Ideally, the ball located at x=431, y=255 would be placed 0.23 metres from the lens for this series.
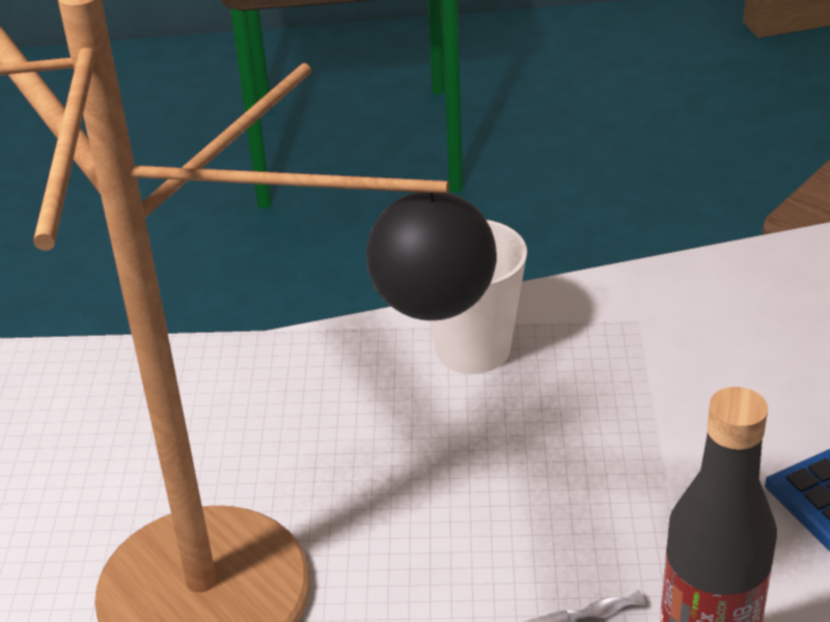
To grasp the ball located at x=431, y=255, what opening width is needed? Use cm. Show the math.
Depth ≈ 72.8 cm
Edge pixels: (366, 256), (496, 256)
Size in the image = 496 − 366 = 130 px
Focal length ≈ 1450 px
Real size = depth × size in the image / focal length = 72.8 × 130 / 1450 = 6.5 cm
